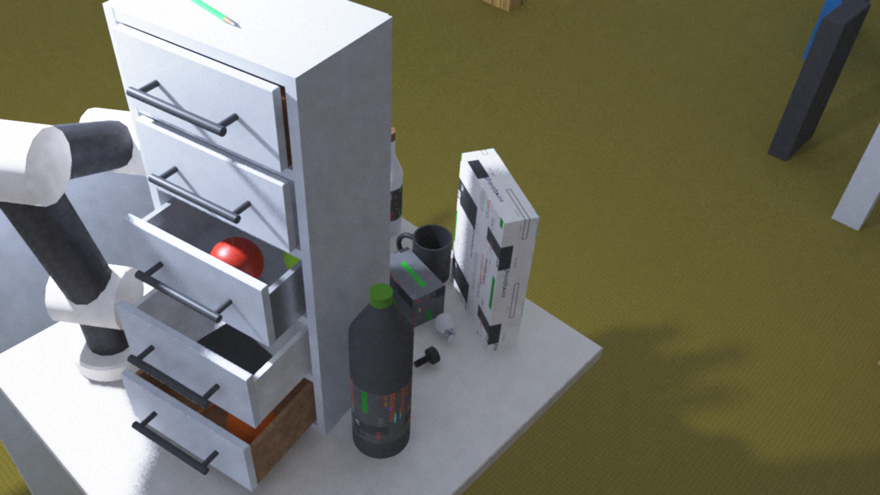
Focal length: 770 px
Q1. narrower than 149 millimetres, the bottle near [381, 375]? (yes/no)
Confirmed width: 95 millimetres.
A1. yes

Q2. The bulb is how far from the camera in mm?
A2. ~1480 millimetres

